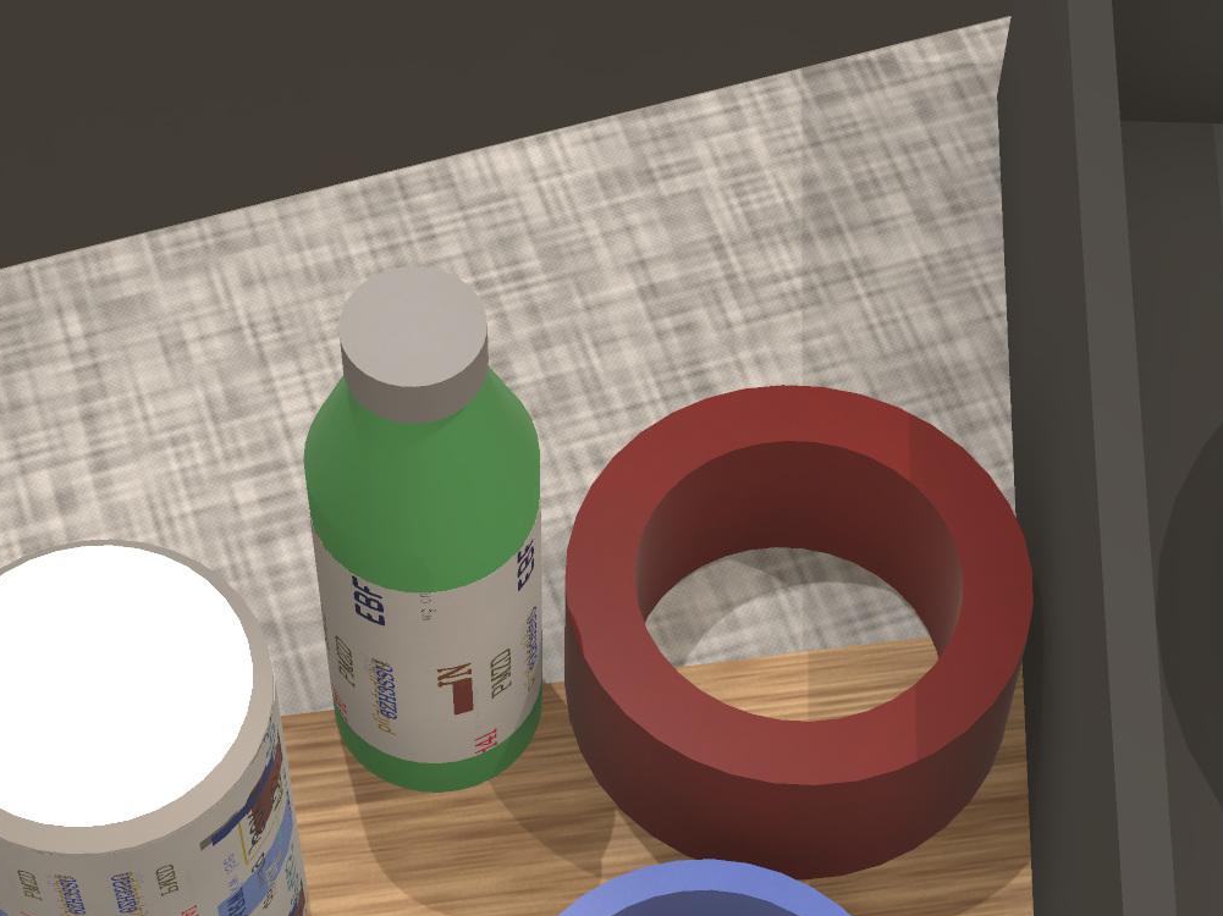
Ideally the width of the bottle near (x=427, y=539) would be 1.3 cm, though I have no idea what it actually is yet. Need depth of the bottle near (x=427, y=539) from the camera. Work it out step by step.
Real size: about 5.0 cm
Opposite edges: (312, 542), (541, 516)
Size in pixels = sqrt((541 - 312)^2 + (542 - 516)^2) = 230 px
Focal length: about 3190 px
Distance = focal length * real size / size in pixels = 3190 * 5.0 / 230 = 69.3 cm
